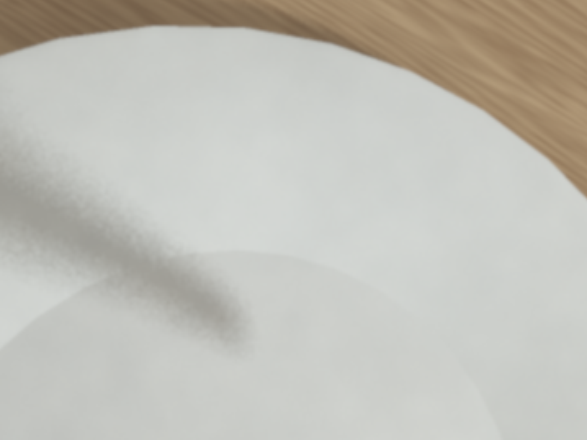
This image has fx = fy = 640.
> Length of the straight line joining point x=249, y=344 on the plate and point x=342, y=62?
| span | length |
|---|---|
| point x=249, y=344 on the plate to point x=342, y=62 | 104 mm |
104 mm
